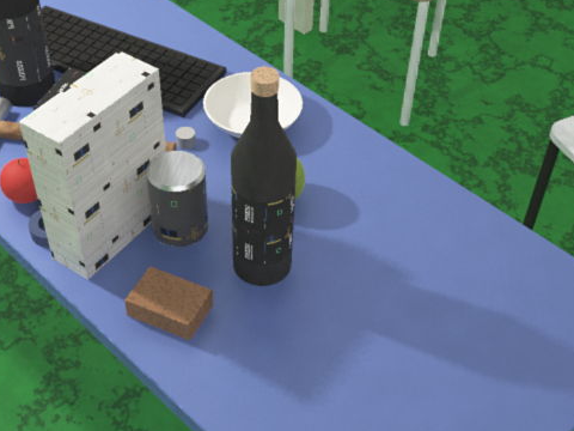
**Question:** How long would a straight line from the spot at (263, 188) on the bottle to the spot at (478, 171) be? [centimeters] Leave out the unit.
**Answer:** 168.3

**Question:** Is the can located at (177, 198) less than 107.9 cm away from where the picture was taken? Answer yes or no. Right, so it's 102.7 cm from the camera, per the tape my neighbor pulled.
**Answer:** Yes.

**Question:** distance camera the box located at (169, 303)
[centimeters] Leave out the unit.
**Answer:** 99.3

